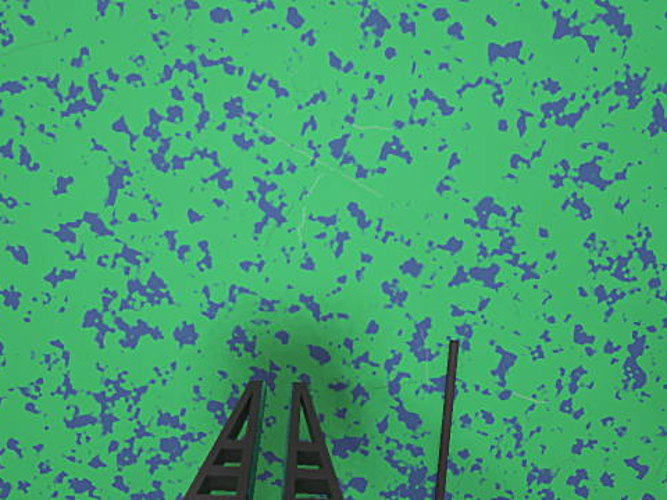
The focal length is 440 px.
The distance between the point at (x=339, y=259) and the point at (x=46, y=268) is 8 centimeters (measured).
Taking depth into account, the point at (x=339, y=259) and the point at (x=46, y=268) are 8 centimeters apart.
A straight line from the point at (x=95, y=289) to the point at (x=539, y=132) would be 13 centimeters long.
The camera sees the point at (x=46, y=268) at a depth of 12 centimeters.
